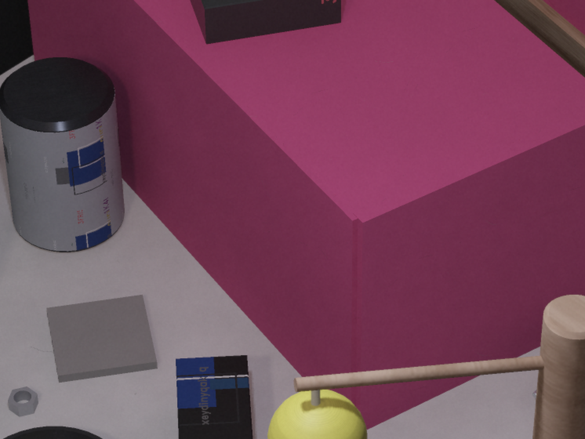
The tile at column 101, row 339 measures 0.06 m across.
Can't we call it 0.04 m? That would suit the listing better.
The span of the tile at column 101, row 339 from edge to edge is 0.06 m.
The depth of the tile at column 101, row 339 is 1.49 m.
